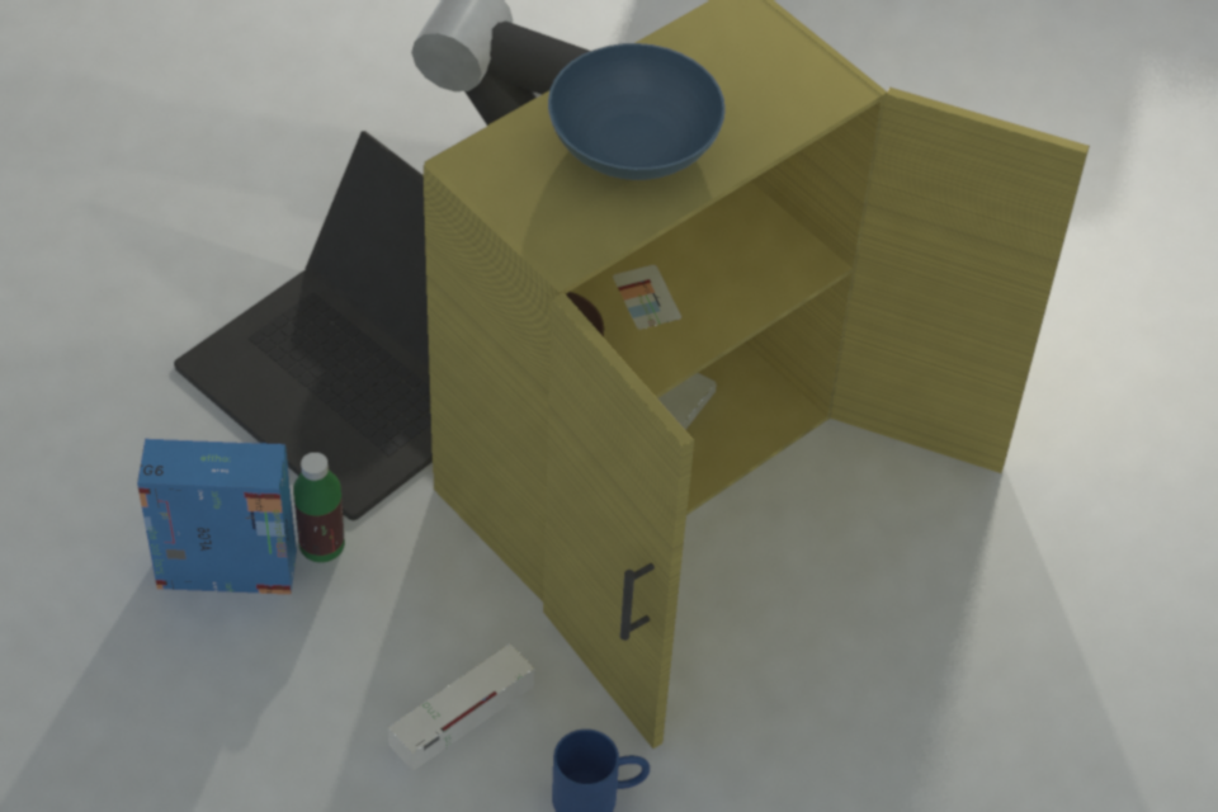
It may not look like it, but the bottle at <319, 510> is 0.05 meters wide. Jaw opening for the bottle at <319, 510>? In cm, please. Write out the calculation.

Physical span ≈ 5.0 cm (given)
There's nothing to calculate: the width is 5.0 cm.
